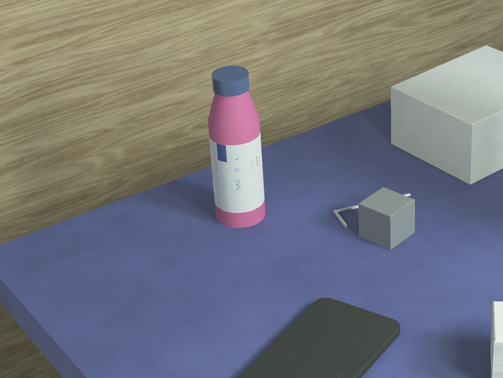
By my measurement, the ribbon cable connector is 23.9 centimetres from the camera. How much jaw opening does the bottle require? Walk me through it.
Distance ≈ 107.7 cm
Opposite edges: (210, 148), (260, 144)
Apparent span = √((260 − 210)² + (148 − 144)²) = 50 px
Focal length ≈ 1310 px
True span = distance × apparent span ÷ focal length = 107.7 × 50 ÷ 1310 = 4.1 cm
